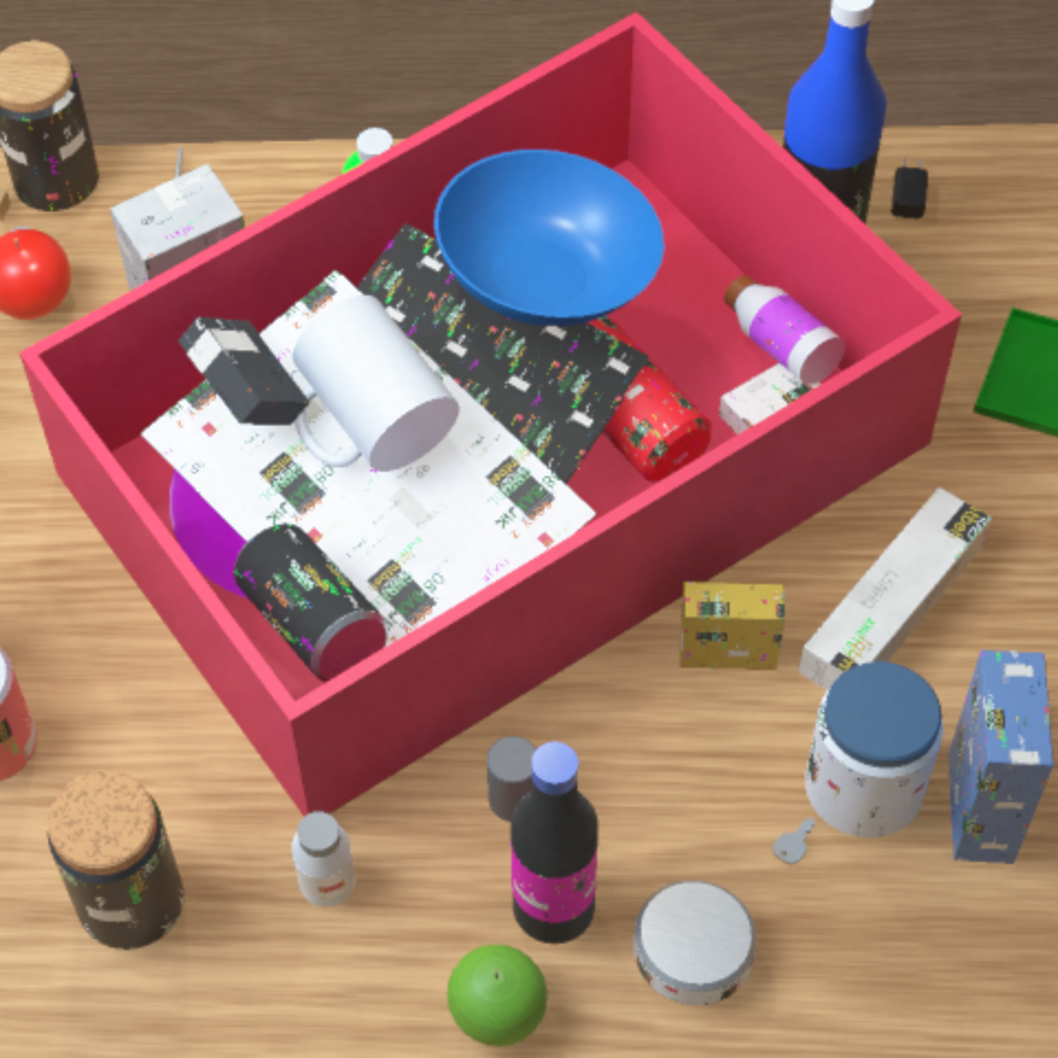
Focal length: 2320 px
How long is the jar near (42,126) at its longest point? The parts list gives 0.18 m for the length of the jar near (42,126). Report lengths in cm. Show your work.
Physical size = 18.0 cm, as given
No estimate is needed, so the answer is 18.0 cm.
